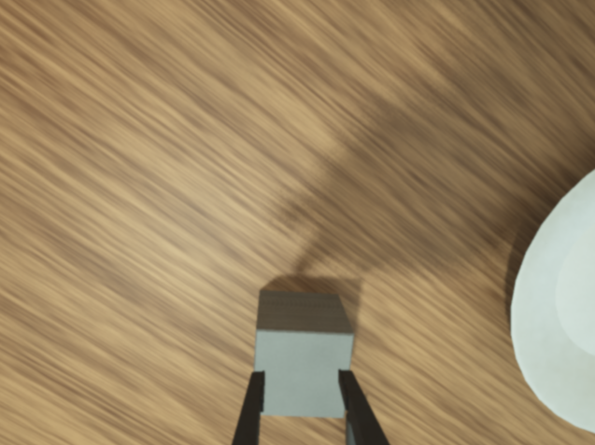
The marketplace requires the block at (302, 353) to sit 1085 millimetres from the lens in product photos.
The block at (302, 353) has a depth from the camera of 176 millimetres.
